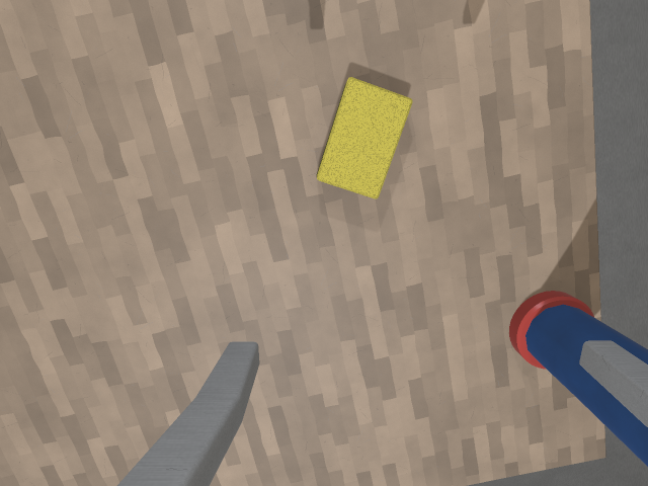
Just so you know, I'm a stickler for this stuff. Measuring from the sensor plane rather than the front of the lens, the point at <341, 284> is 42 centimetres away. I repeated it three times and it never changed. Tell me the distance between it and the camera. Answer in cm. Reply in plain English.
The point at <341, 284> is at a depth of 42 centimetres.
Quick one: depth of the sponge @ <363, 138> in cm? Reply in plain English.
The camera sees the sponge @ <363, 138> at a depth of 35.2 centimetres.
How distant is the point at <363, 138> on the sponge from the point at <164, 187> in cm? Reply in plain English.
The straight-line distance between the point at <363, 138> on the sponge and the point at <164, 187> is 21.1 centimetres.
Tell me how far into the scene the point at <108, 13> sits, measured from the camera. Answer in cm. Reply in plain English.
The camera sees the point at <108, 13> at a depth of 34.8 centimetres.
